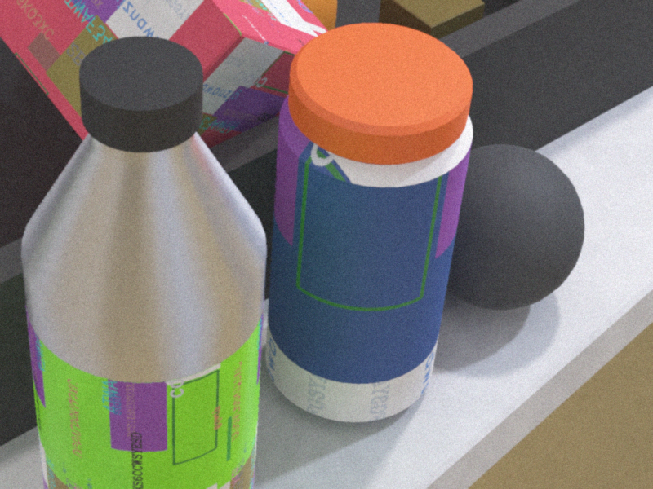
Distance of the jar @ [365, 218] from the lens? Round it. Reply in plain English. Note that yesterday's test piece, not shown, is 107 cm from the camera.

Looks like 47 cm.

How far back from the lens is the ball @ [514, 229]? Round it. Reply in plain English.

Maybe 54 cm.

